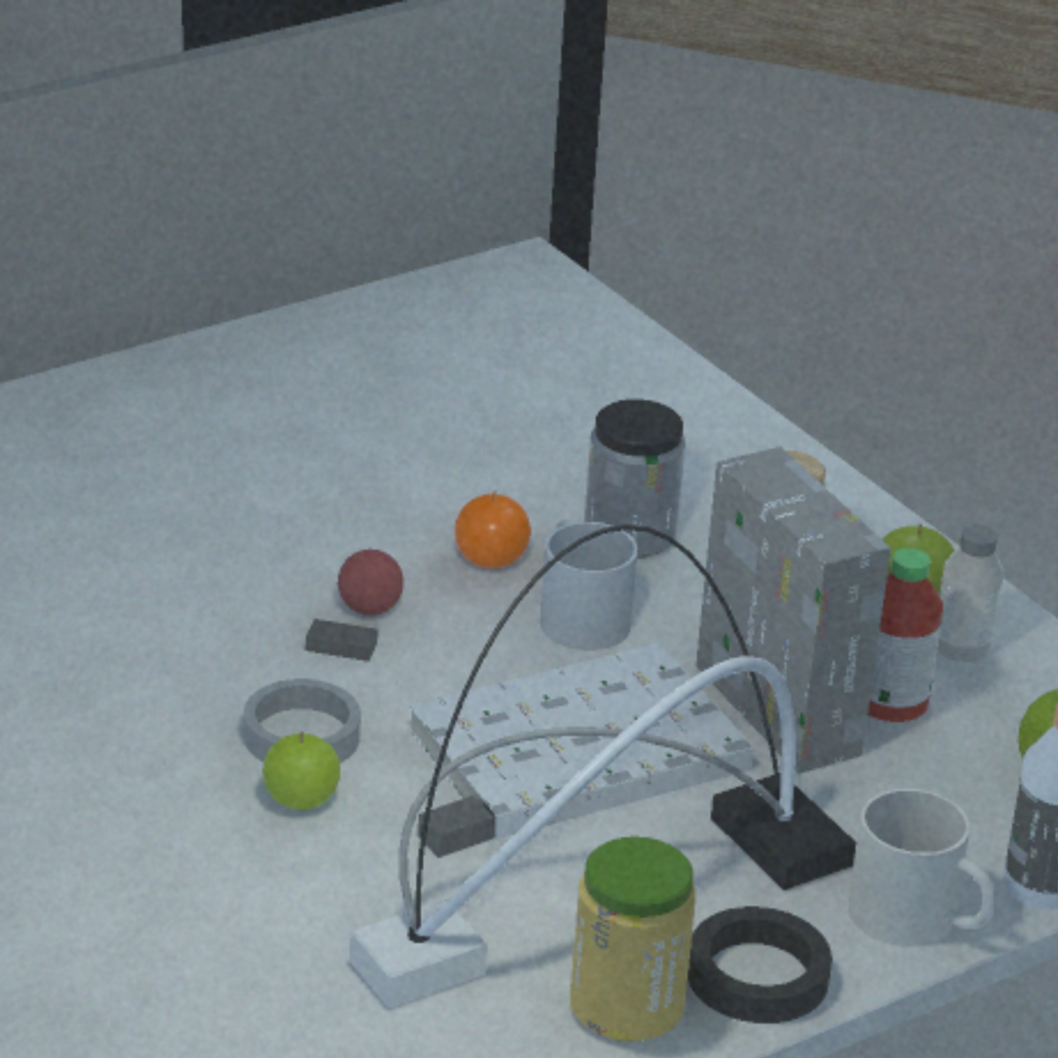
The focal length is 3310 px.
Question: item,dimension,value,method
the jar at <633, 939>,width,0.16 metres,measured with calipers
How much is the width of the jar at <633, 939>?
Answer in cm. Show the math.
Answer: Physical size ≈ 16.0 cm (as stated)
No estimate is needed, so the answer is 16.0 cm.
